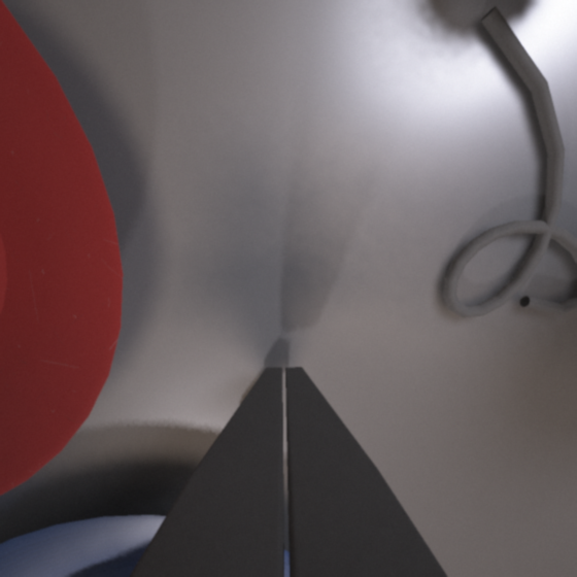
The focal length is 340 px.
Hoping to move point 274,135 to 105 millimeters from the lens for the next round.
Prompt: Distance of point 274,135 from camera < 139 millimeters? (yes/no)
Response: Yes

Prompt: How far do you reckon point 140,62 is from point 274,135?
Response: ~41 millimeters

